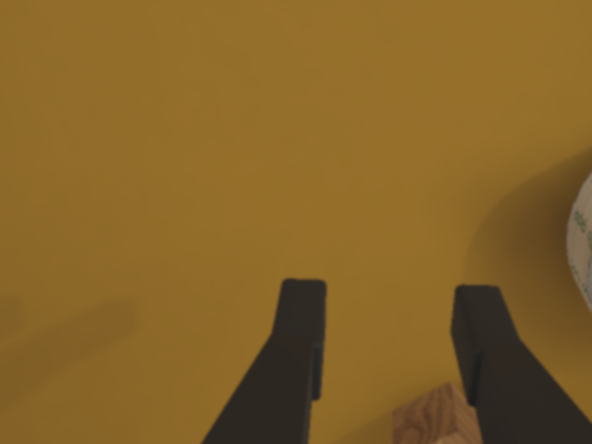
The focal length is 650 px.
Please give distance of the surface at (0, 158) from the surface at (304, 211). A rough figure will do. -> 11cm
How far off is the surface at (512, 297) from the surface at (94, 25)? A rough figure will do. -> 17cm
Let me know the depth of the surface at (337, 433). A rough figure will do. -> 27cm
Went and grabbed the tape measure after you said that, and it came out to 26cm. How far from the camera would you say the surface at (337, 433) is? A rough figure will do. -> 26cm
